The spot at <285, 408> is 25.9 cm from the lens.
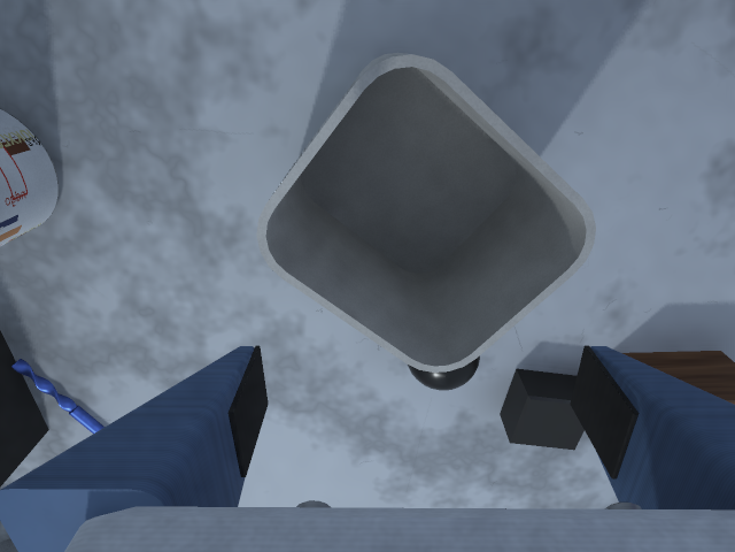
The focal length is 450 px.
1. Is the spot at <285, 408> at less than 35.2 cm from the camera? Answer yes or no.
Yes
